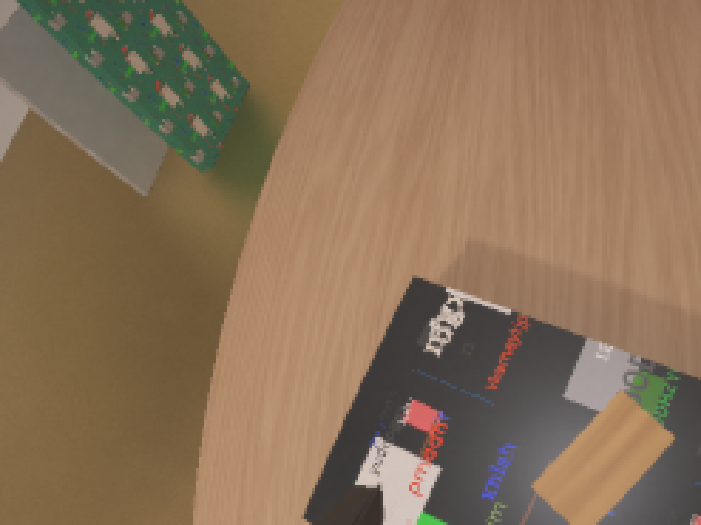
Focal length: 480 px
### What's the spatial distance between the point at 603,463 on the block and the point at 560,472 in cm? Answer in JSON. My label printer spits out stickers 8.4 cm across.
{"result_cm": 1.6}

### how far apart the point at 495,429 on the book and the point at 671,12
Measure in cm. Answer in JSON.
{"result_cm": 34.6}

